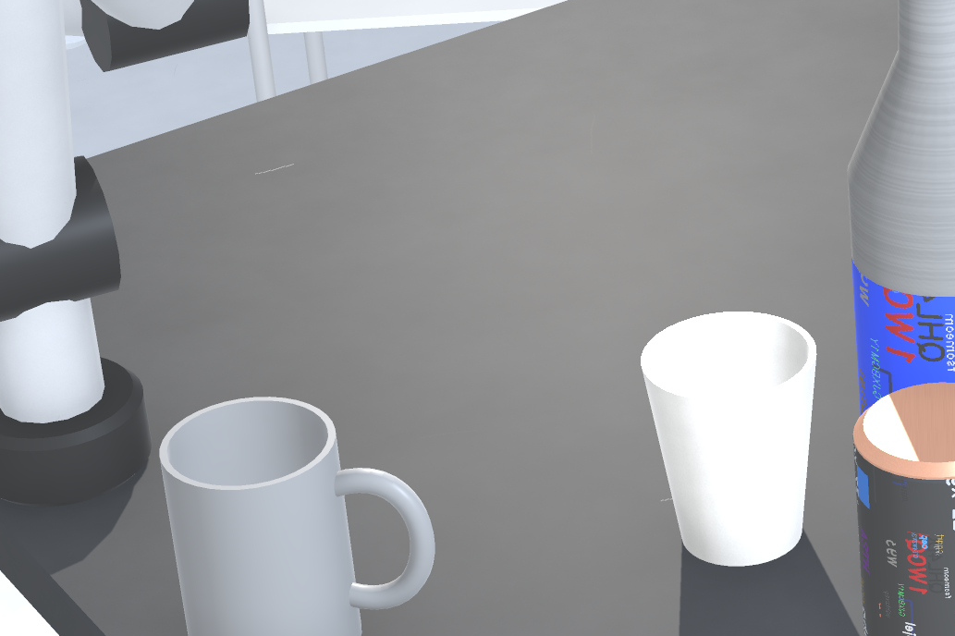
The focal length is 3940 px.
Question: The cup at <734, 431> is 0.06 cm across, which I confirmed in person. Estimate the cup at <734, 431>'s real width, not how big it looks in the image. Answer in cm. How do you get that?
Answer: 0.06 cm can't be right, so I'll go by the picture.
Distance from the camera ≈ 161.3 cm
Edges: (658, 439), (809, 439)
Size in the image = 809 - 658 = 151 px
True size = distance from the camera × size in the image / focal length = 161.3 × 151 / 3940 = 6.2 cm
